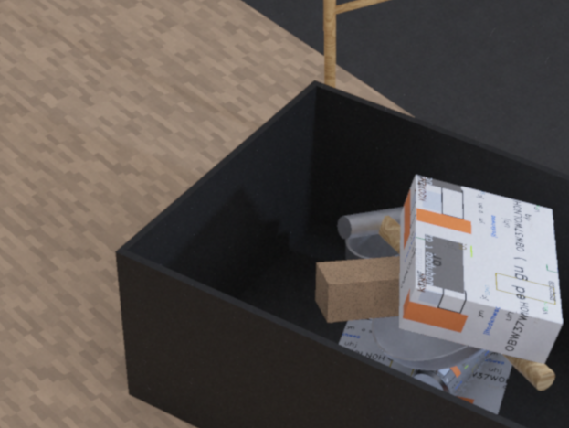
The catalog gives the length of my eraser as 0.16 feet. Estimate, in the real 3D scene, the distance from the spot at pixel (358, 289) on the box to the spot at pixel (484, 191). 0.8 feet.
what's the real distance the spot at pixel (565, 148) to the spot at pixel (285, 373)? 5.6 feet.
